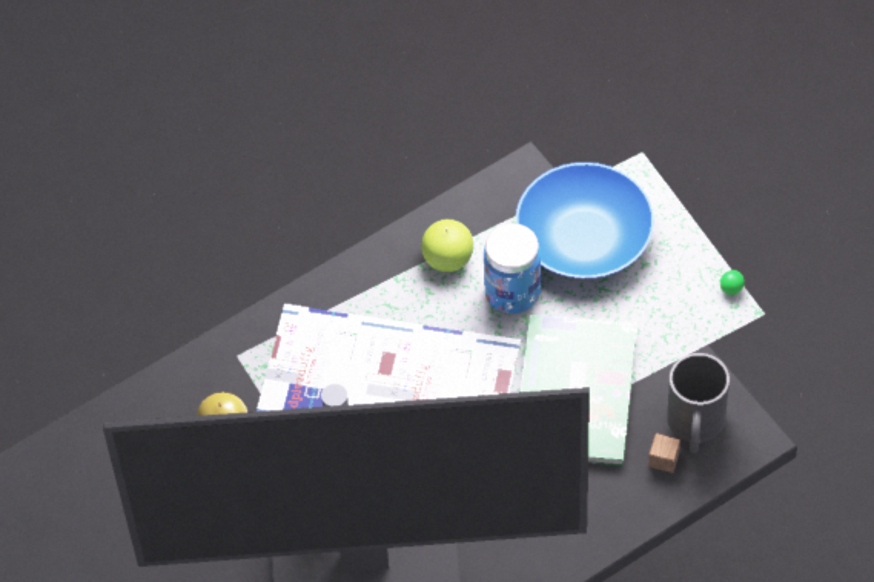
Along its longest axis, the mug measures 0.12 m.
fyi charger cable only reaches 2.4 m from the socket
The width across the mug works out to 0.07 m.
